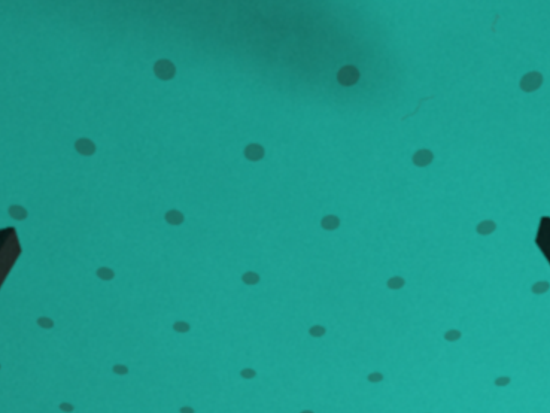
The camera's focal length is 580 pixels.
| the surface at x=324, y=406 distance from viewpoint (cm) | 19.7 |
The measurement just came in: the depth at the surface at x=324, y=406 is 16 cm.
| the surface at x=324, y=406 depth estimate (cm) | 16 |
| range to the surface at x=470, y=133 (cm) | 11.2 |
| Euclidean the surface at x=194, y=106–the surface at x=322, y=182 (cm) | 3 |
